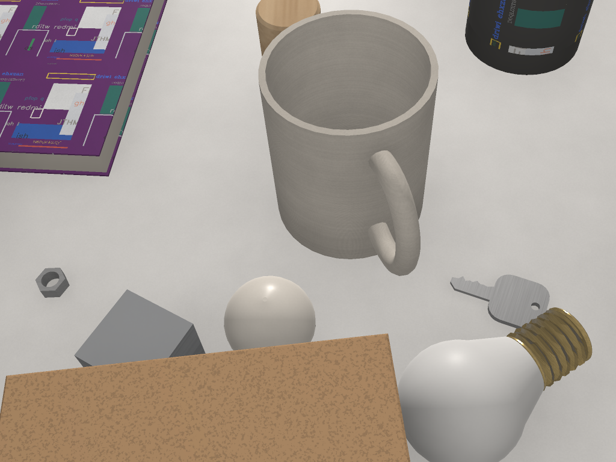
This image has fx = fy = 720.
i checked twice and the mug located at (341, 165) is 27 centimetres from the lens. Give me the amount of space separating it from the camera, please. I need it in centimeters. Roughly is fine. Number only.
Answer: 27
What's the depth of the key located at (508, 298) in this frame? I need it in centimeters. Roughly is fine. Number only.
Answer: 30
